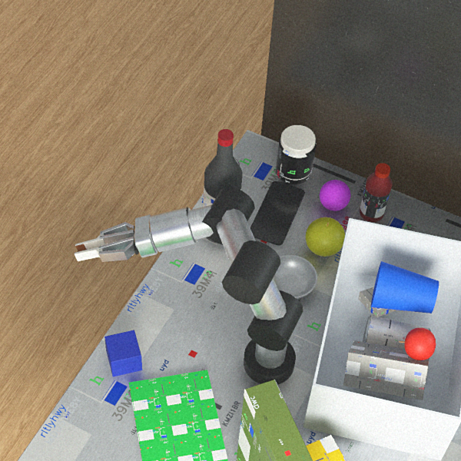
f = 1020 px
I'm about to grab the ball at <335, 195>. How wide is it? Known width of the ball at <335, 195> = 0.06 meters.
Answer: 0.06 meters
